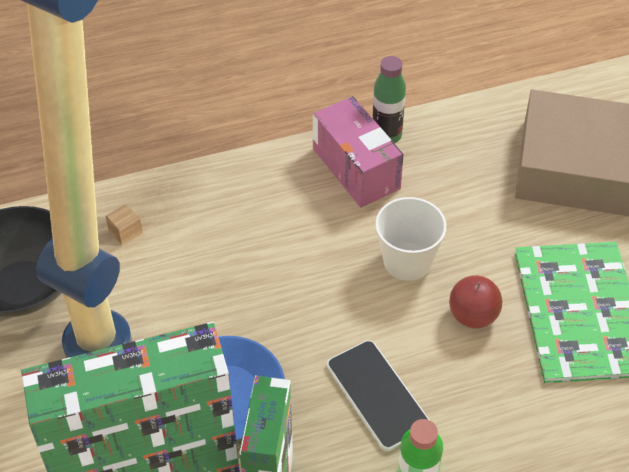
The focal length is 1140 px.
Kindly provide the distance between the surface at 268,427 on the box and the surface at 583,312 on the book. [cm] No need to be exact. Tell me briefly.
I get 49 cm.
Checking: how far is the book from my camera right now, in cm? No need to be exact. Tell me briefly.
I'd say 146 cm.
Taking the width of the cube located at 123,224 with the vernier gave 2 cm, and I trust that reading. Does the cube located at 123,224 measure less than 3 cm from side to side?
yep
